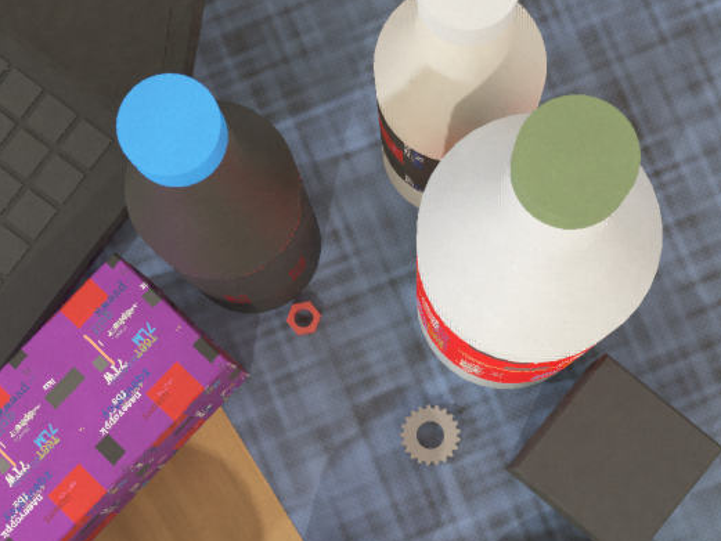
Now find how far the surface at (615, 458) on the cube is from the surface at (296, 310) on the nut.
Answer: 15 cm
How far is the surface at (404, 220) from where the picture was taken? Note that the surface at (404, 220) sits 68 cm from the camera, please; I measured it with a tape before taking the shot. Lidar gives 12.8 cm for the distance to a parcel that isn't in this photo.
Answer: 68 cm
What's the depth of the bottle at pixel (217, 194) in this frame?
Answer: 49.1 cm
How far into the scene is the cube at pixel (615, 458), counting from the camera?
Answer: 60.6 cm
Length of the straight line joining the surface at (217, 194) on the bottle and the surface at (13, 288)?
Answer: 20.8 cm
